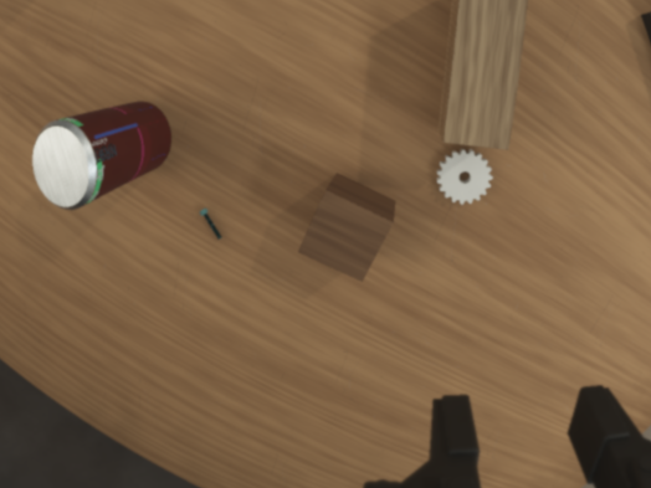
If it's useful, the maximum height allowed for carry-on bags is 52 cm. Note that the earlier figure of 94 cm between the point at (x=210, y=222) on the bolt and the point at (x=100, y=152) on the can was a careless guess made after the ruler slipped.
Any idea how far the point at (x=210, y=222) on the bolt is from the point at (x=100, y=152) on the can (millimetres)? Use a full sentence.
The straight-line distance between the point at (x=210, y=222) on the bolt and the point at (x=100, y=152) on the can is 142 mm.
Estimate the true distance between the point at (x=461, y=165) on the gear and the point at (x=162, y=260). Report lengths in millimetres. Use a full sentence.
The Euclidean distance from the point at (x=461, y=165) on the gear to the point at (x=162, y=260) measures 303 mm.
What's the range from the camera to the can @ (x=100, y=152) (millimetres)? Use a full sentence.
The can @ (x=100, y=152) sits 291 mm from the camera.
